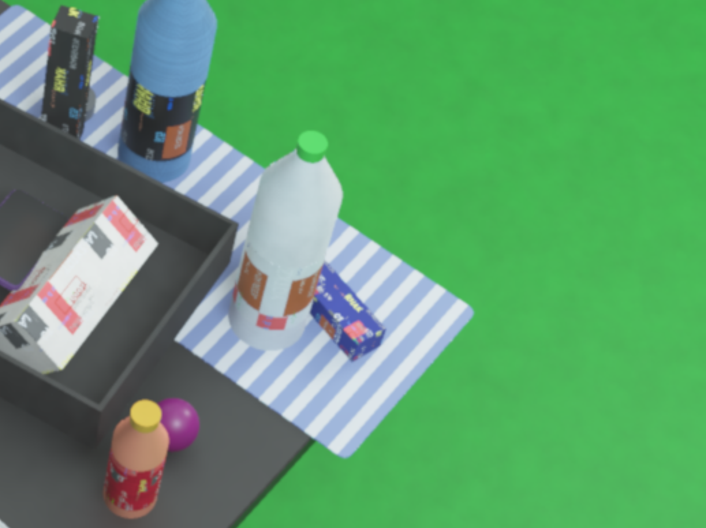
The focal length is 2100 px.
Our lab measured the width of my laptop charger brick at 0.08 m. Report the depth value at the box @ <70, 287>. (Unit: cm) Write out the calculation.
Physical span ≈ 9.0 cm
Edges: (40, 260), (104, 311)
Apparent span = √((104 − 40)² + (311 − 260)²) = 82 px
Depth = focal length × physical span / apparent span = 2100 × 9.0 / 82 = 230.5 cm
